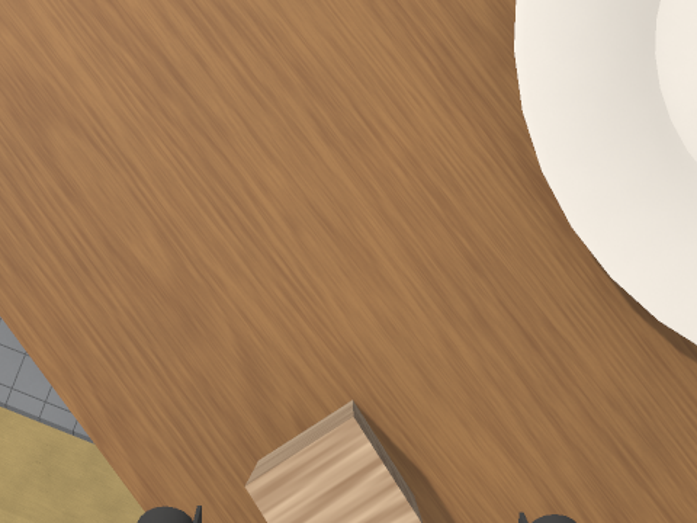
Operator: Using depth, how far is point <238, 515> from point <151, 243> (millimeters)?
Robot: 88 millimetres
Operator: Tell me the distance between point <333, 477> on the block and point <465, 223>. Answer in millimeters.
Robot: 88 millimetres
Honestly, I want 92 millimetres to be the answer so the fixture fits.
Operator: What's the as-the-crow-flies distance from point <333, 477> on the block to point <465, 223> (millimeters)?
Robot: 88 millimetres
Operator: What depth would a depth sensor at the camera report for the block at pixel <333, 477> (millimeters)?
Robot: 224 millimetres
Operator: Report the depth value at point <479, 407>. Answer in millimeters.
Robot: 259 millimetres
